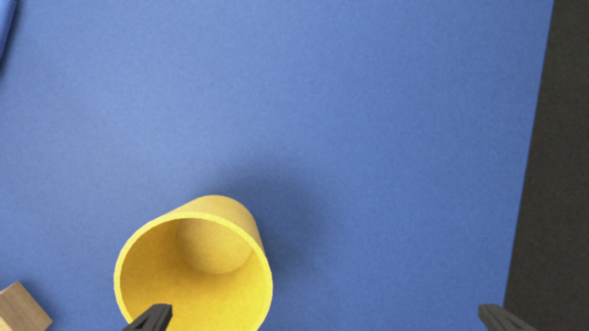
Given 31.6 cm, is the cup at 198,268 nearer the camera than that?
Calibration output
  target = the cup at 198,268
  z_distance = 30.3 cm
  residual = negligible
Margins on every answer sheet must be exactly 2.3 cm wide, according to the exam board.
Yes
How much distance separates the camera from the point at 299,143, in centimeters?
28.9 cm
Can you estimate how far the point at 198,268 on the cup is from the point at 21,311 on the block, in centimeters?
11.9 cm
